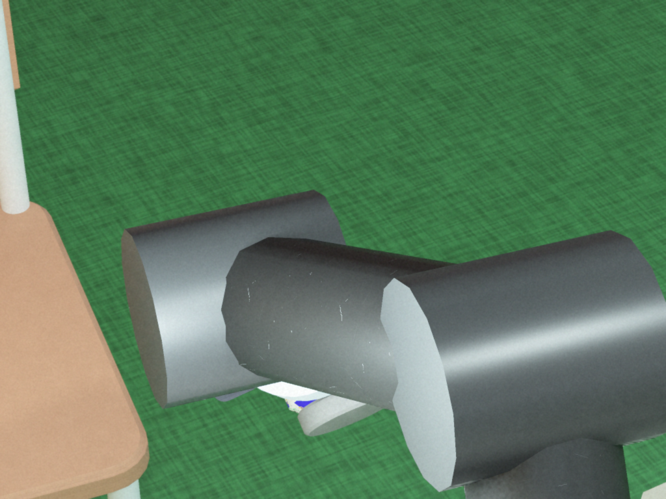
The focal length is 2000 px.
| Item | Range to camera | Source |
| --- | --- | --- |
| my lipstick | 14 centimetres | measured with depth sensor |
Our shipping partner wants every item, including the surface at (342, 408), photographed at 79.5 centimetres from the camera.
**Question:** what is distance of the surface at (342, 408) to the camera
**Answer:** It's about 120.9 centimetres away.

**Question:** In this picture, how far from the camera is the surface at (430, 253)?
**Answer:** Close to 266.3 centimetres.

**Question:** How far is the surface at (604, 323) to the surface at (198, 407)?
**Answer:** Straight line: 163.3 centimetres.

